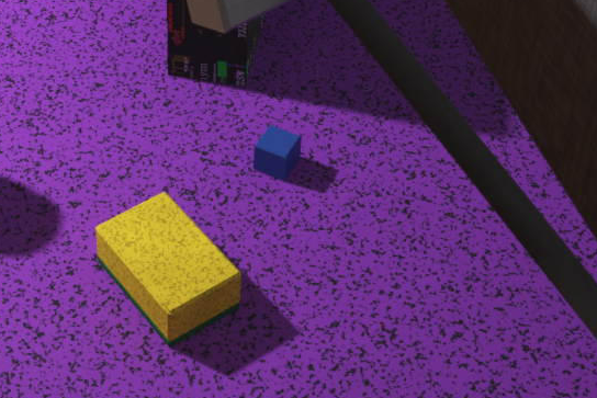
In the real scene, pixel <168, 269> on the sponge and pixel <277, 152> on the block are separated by 5.6 inches, point to point.
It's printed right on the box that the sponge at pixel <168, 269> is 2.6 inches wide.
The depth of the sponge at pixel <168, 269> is 33 inches.
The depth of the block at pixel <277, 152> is 36.7 inches.
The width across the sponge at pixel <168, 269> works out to 2.6 inches.
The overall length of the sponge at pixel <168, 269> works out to 3.8 inches.
